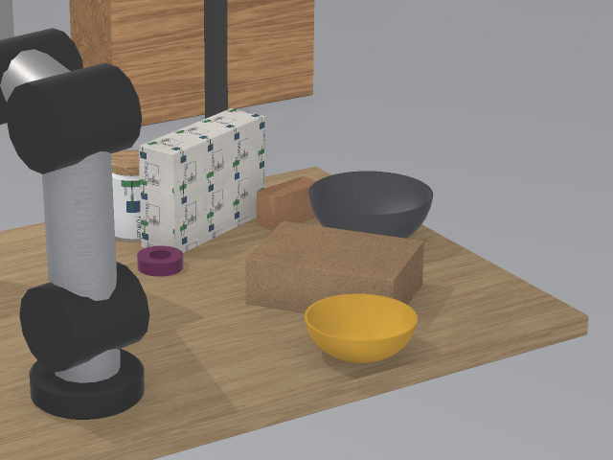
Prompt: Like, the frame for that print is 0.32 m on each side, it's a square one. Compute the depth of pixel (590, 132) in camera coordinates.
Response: ~5.23 m

